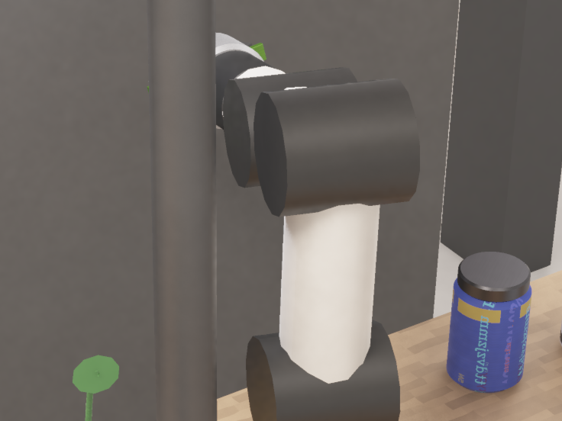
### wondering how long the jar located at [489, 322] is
0.13 m

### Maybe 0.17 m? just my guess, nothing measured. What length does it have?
0.13 m

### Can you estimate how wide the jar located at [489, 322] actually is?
0.07 m

